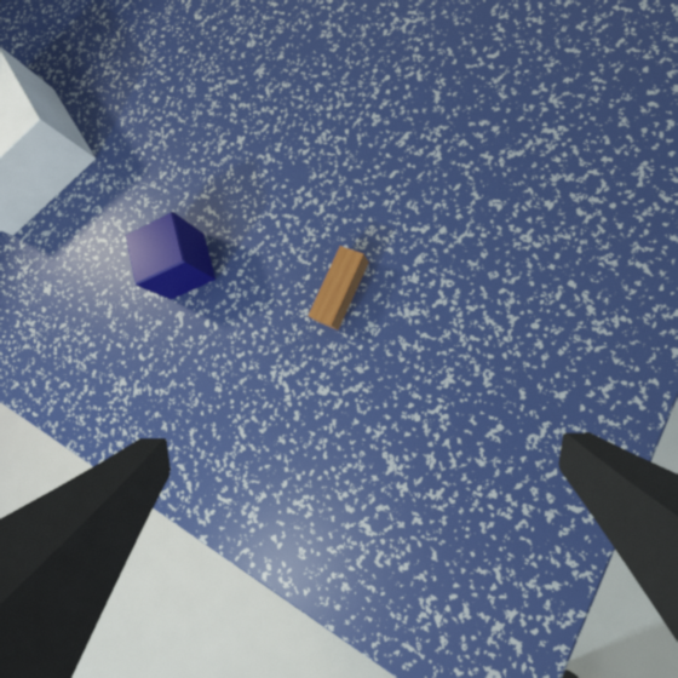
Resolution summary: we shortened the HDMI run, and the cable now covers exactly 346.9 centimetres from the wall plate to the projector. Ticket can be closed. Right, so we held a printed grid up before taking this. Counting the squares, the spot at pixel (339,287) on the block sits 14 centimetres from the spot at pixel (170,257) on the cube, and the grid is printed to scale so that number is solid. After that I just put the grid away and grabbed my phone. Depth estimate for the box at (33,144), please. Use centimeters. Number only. 42.5
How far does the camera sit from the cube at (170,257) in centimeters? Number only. 36.1
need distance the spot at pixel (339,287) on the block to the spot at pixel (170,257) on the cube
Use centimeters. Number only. 14
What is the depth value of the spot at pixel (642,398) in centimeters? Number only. 29.1
